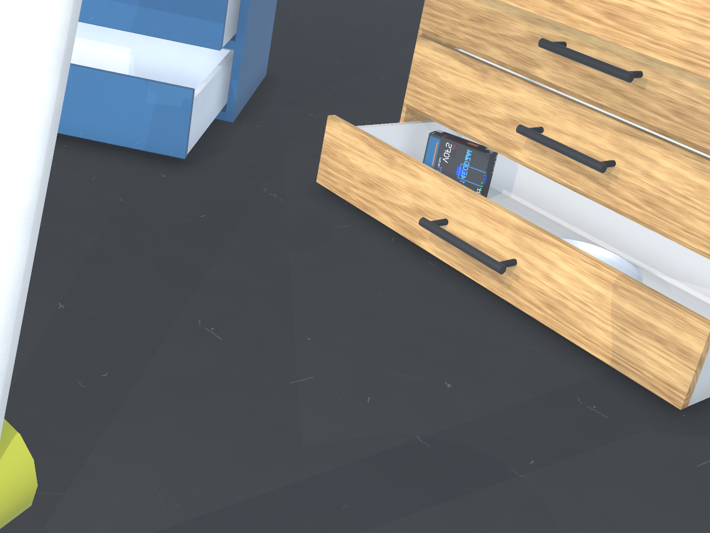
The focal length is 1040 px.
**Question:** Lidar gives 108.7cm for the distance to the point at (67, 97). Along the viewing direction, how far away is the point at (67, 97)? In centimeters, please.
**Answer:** 108.7 cm.

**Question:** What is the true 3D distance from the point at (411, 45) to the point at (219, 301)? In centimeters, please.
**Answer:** Approx. 109.4 cm.

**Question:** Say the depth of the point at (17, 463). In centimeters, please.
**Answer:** Approx. 44.9 cm.

